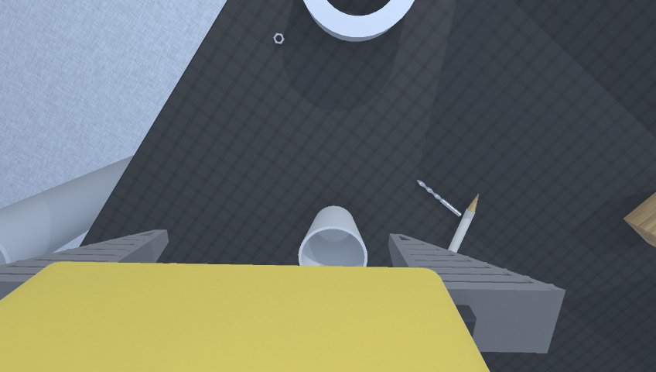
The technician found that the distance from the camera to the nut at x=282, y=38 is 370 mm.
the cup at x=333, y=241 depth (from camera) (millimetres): 443
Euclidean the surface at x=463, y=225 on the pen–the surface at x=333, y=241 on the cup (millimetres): 161
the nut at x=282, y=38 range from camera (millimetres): 370
